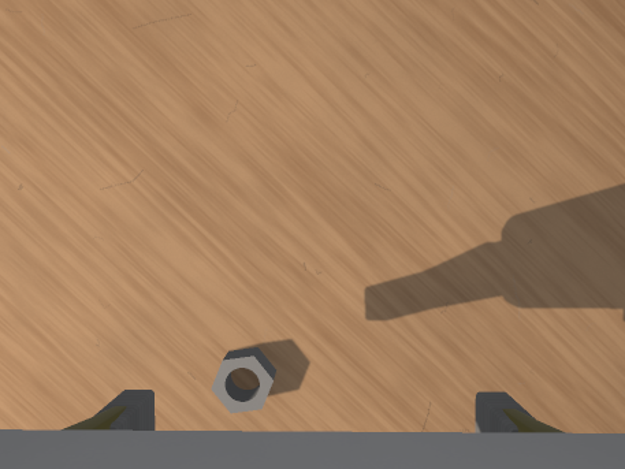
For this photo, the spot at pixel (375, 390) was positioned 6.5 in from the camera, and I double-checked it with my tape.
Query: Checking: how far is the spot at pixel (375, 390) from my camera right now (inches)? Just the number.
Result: 6.5
